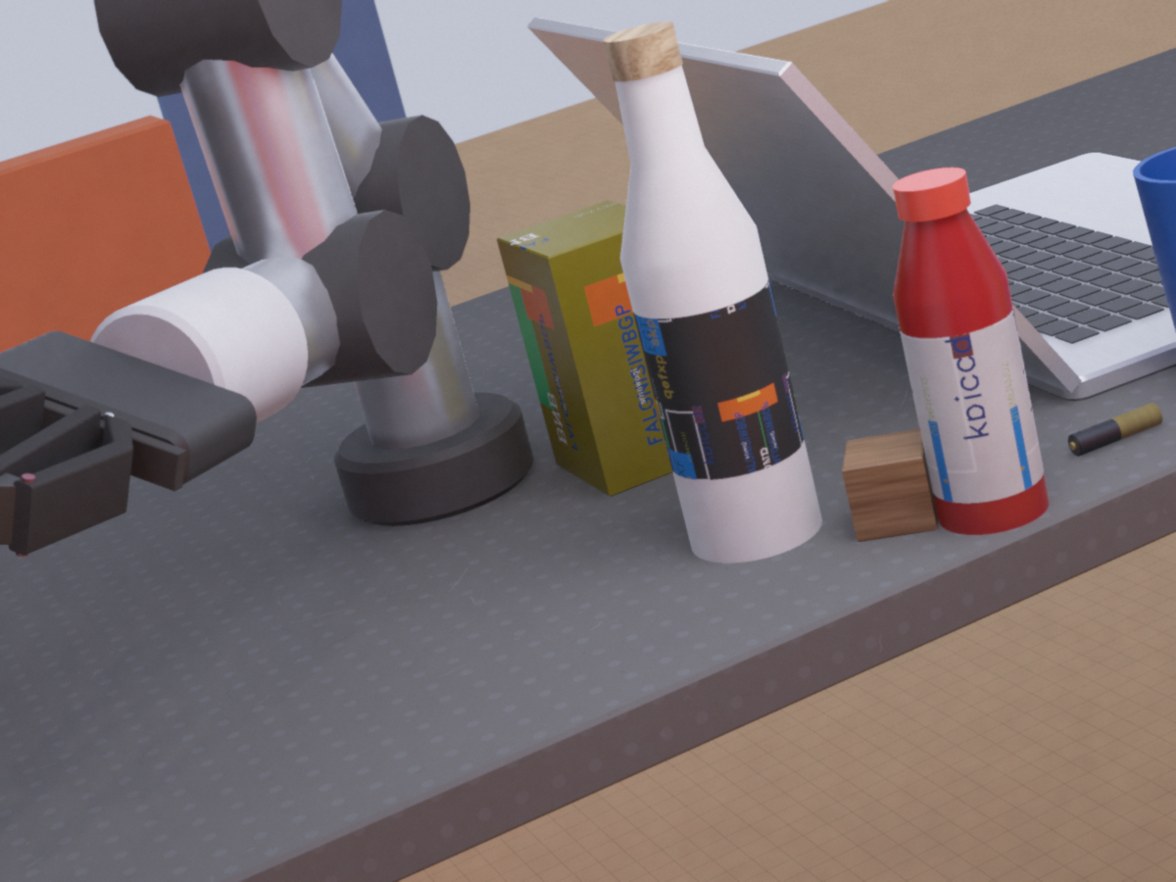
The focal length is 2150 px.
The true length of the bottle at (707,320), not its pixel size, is 23.5cm.
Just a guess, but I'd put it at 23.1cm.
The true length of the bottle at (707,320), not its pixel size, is 23.5cm.
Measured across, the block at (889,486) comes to 3.5cm.
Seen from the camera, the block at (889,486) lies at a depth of 91.9cm.
